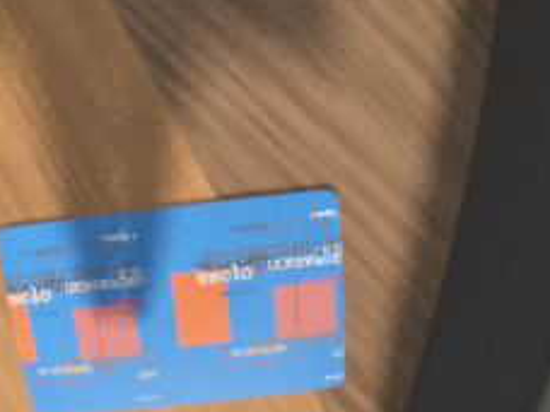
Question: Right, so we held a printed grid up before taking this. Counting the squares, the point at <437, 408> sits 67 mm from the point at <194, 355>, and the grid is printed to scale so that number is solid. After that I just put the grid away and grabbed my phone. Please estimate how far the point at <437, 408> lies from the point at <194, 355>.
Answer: 67 mm

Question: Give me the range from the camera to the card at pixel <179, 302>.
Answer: 164 mm

